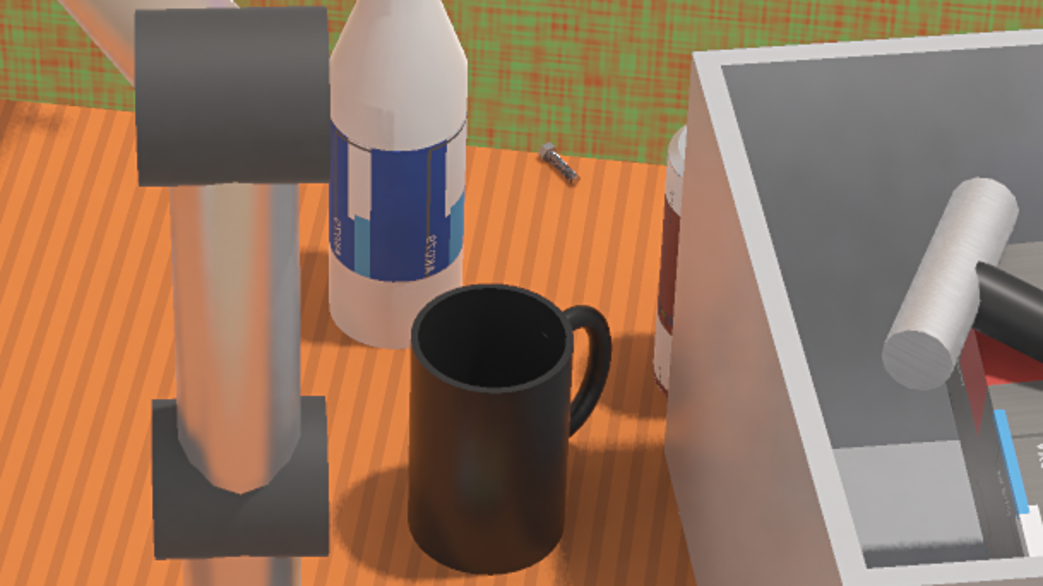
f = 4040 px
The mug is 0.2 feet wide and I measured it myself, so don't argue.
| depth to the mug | 4.8 feet. |
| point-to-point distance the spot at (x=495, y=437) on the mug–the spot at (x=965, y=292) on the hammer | 0.6 feet. |
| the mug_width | 0.2 feet. |
